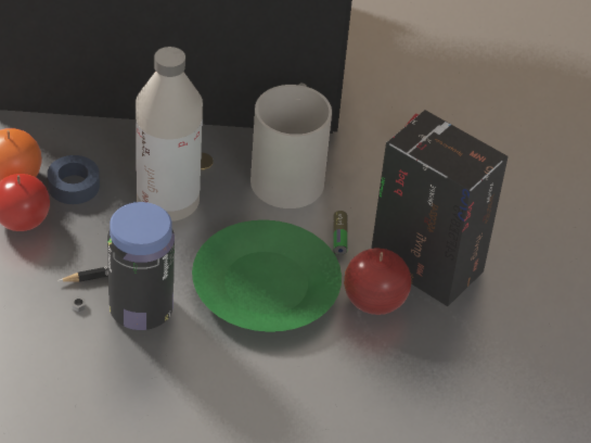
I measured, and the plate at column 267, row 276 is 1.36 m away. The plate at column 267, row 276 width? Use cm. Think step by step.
Distance from the camera = 136.0 cm (your figure)
Edges: (192, 275), (341, 275)
Size in the image = 341 - 192 = 149 px
Focal length ≈ 1620 px
Physical size = distance from the camera * size in the image / focal length = 136.0 * 149 / 1620 = 12.5 cm
